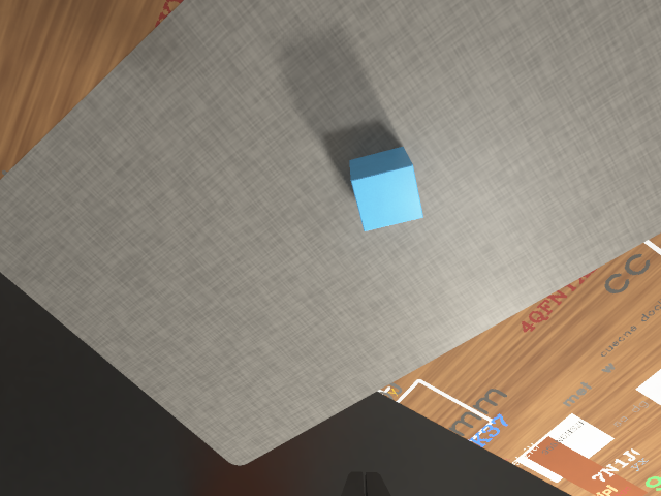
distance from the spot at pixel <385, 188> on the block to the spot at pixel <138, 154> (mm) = 172
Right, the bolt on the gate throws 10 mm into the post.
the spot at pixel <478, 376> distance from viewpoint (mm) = 397
